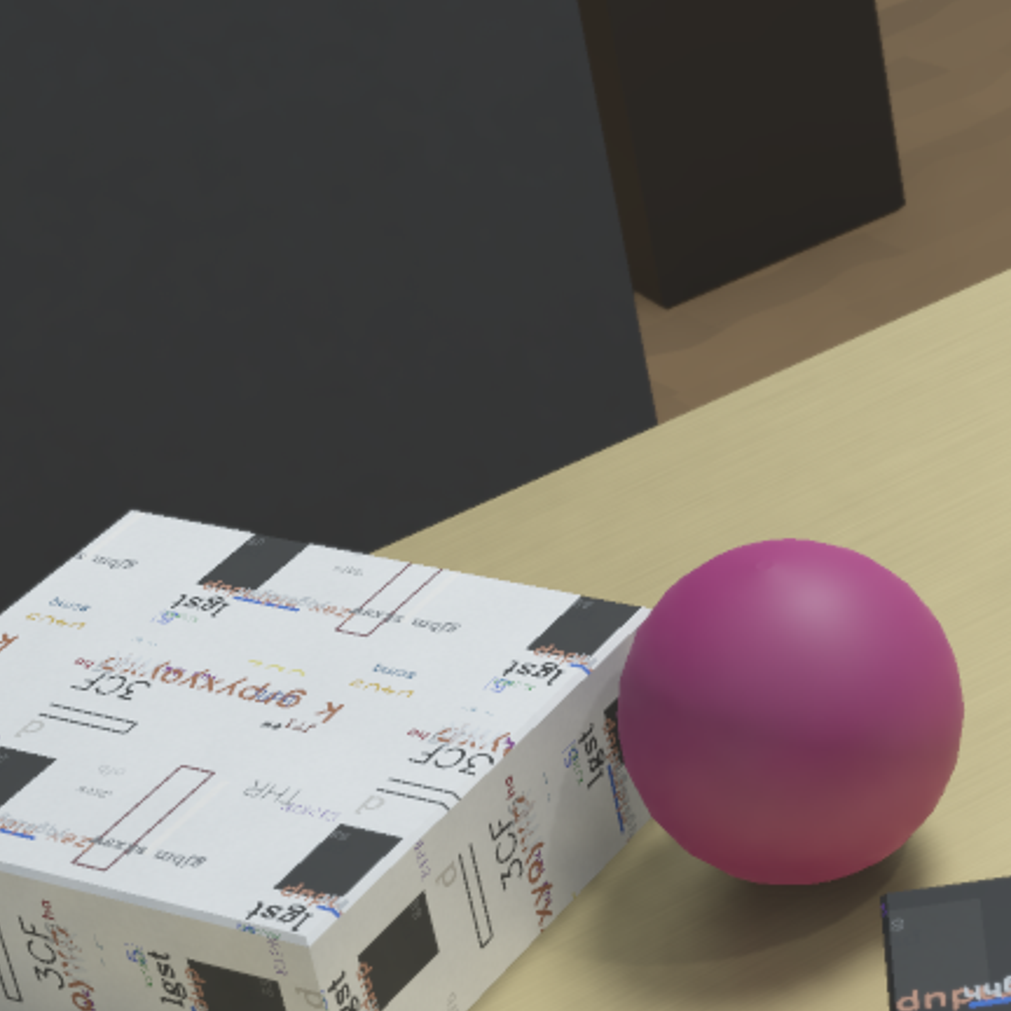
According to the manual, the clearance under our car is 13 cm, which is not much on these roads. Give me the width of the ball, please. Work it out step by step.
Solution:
Distance ≈ 47.6 cm
Opposite edges: (619, 711), (963, 711)
Size in pixels = 963 - 619 = 344 px
Focal length ≈ 3920 px
True size = distance × size in pixels / focal length = 47.6 × 344 / 3920 = 4.2 cm
